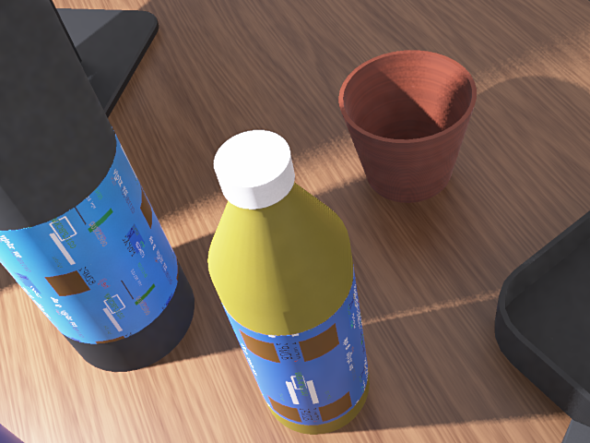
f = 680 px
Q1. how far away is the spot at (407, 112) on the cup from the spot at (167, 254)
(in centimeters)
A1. about 21.7 cm

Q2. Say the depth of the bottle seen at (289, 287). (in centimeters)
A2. about 28.6 cm

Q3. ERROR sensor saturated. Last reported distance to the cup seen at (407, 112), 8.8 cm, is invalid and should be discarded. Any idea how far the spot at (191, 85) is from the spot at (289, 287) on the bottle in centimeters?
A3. about 37.7 cm

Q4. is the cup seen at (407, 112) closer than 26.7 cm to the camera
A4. no

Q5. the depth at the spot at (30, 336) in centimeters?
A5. about 47.5 cm

